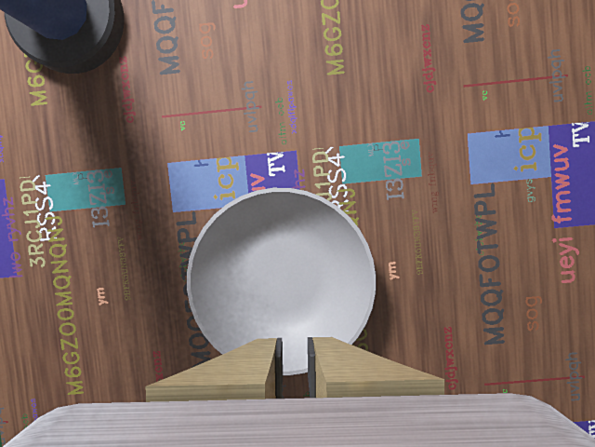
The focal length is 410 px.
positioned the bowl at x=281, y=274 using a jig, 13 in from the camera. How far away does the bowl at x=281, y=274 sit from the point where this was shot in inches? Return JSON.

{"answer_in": 13}

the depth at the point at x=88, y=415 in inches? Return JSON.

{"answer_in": 3}

